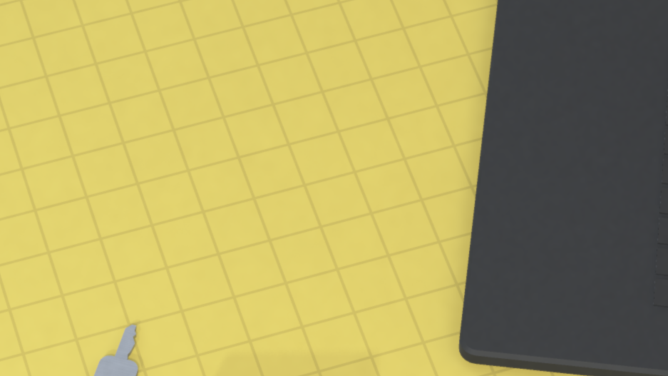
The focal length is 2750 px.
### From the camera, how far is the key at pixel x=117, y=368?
1.38 m.

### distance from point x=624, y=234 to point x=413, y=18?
0.18 m.

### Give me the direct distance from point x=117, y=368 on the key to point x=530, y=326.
0.21 m.

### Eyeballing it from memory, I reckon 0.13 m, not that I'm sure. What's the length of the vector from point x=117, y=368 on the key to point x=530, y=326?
0.21 m.

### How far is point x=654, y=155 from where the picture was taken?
1.45 m.

